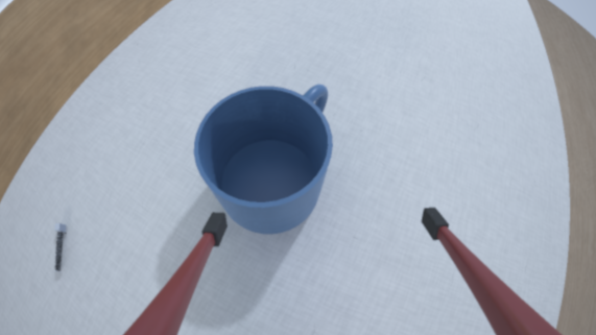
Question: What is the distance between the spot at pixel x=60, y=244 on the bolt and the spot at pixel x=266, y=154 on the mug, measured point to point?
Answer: About 22.7 centimeters

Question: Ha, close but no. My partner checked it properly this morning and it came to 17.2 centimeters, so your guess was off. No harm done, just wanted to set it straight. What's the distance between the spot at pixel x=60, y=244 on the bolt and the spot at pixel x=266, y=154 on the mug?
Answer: 17.2 centimeters

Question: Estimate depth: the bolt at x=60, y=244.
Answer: About 14.8 centimeters

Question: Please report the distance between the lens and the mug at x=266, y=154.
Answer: About 18.8 centimeters

